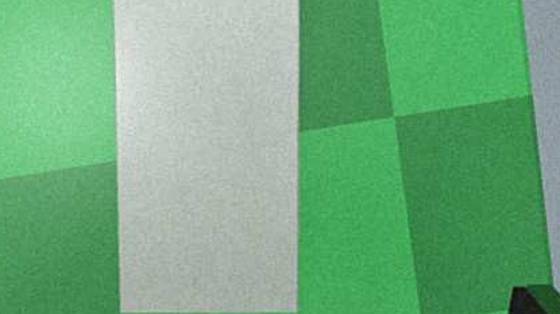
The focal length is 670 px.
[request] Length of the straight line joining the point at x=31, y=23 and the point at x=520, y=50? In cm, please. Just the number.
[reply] 10.5
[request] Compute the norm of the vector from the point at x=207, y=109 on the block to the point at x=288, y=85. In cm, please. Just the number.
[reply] 1.5
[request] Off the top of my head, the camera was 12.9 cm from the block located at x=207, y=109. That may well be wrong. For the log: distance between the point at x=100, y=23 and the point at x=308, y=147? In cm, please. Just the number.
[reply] 5.2
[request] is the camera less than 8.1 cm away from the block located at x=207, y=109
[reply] no
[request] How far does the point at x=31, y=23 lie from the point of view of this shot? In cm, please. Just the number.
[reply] 14
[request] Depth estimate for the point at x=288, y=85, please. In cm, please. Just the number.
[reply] 12
